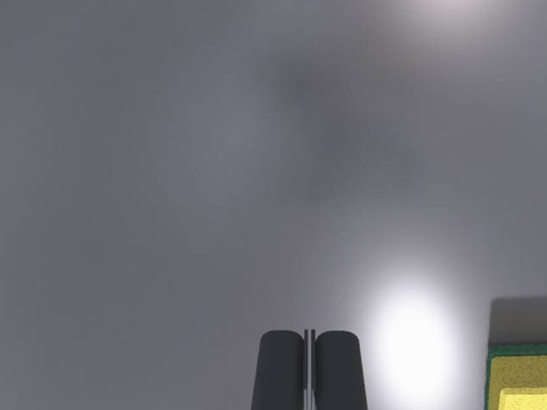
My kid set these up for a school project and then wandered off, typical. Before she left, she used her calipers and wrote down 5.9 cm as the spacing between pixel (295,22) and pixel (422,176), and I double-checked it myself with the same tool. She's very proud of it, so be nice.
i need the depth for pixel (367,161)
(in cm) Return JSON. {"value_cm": 14.7}
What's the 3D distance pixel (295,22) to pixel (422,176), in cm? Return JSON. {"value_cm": 5.9}
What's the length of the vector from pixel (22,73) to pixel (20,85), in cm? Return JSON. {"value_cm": 0.4}
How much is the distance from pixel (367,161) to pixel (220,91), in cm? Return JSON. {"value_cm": 4.9}
